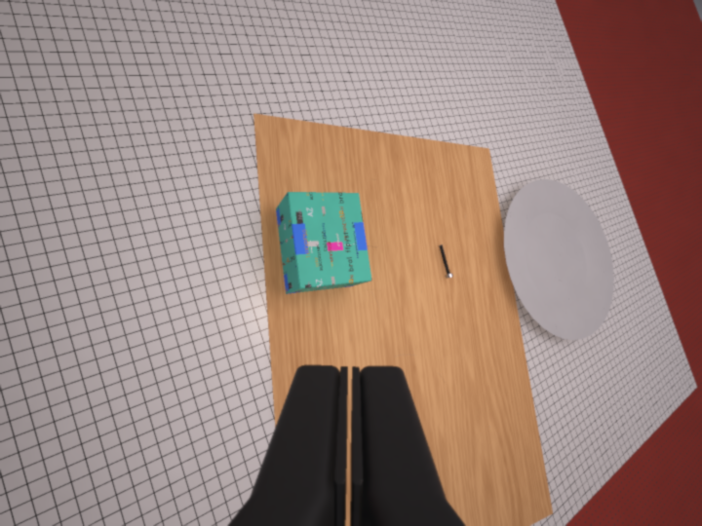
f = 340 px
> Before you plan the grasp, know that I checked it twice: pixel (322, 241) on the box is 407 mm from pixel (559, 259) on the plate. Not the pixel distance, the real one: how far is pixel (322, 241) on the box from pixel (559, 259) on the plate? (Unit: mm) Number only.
407
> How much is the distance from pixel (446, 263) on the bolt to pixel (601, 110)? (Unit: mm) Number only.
2440
